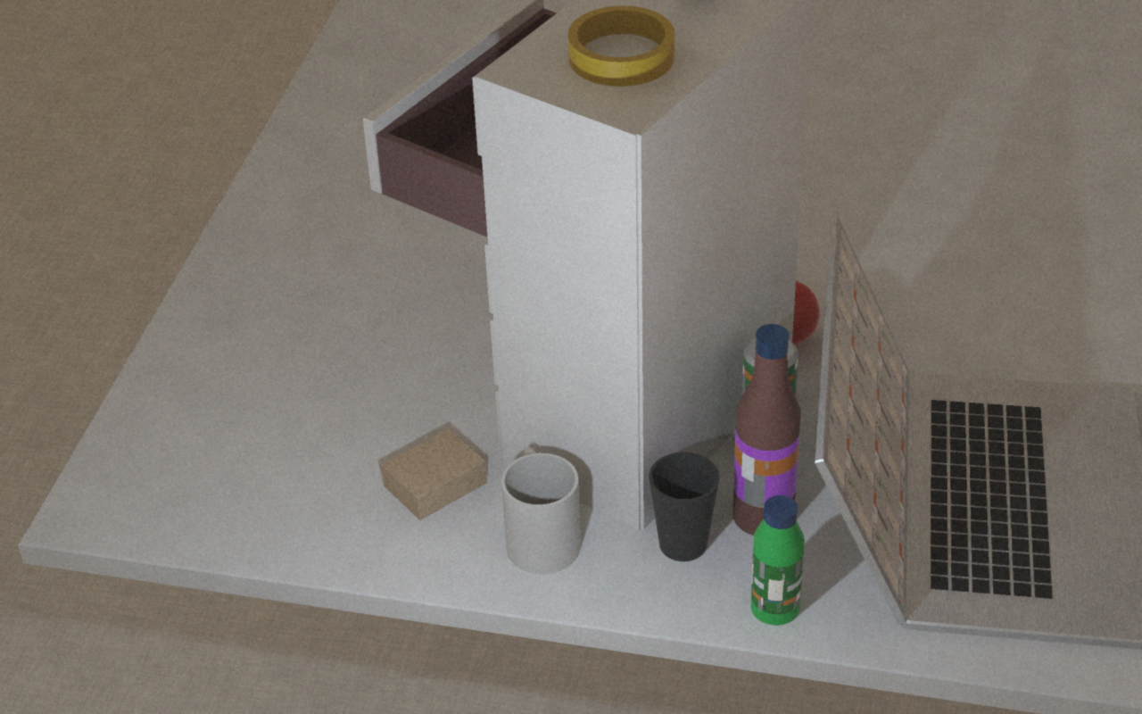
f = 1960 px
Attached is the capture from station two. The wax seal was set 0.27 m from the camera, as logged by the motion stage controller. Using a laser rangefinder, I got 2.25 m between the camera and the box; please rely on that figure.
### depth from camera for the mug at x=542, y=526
around 2.13 m

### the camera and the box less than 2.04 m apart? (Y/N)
N

